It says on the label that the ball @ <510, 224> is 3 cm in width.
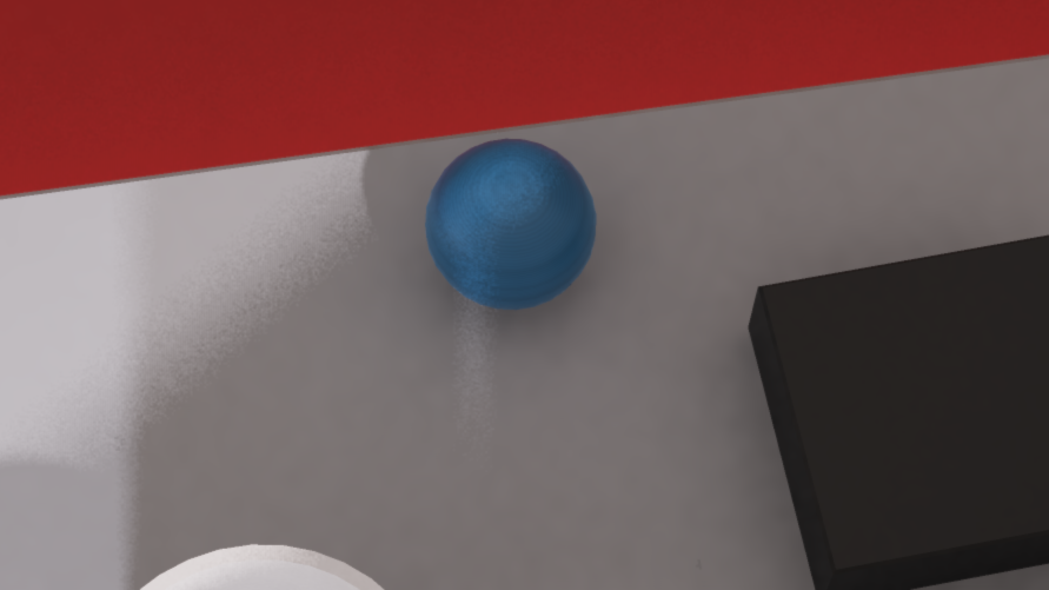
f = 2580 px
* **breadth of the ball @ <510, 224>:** 3 cm
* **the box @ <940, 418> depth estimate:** 44 cm
